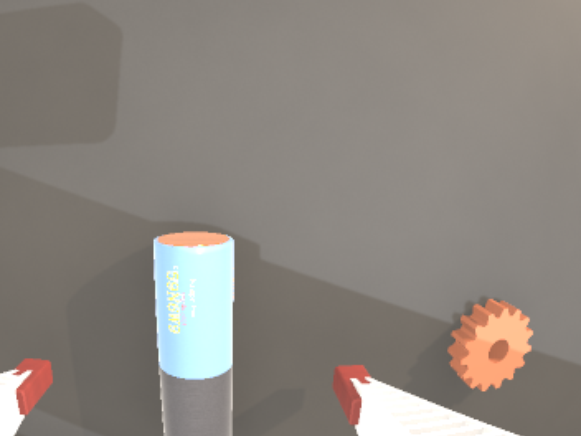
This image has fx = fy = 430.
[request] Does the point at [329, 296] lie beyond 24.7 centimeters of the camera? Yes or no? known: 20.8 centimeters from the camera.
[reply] No
